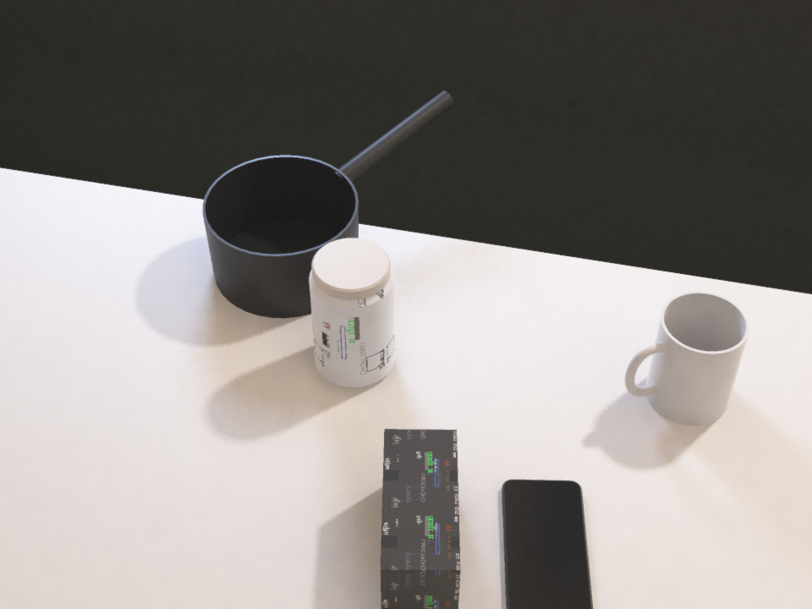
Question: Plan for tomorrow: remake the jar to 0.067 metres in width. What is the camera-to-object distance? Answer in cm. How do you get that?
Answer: True size ~ 8.1 cm
Edges: (311, 312), (393, 312)
Size in pixels = 393 - 311 = 82 px
Focal length ~ 1230 px
Distance from the camera = focal length * true size / size in pixels = 1230 * 8.1 / 82 = 121.5 cm
